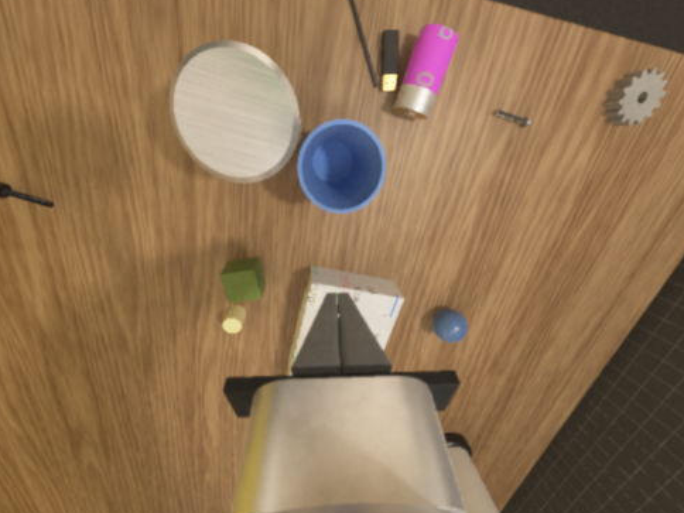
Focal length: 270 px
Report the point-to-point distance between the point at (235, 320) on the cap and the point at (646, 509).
642 millimeters.

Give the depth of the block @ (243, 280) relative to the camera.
274 millimeters.

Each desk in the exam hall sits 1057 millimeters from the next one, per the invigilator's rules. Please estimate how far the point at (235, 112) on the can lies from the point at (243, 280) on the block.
167 millimeters.

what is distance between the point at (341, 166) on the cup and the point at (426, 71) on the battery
105 millimeters.

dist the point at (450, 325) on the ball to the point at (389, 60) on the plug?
288 millimeters.

